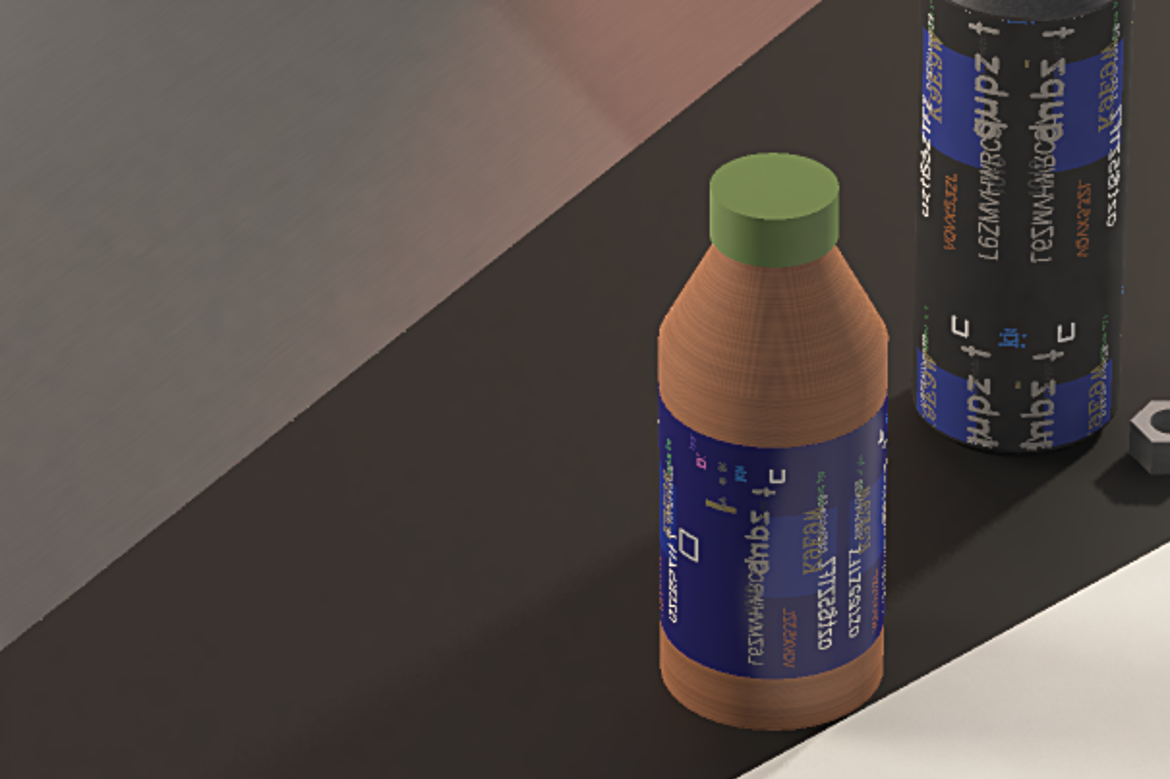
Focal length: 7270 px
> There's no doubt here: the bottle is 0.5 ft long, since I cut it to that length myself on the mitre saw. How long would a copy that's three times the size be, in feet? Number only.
1.5
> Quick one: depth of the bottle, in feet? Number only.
6
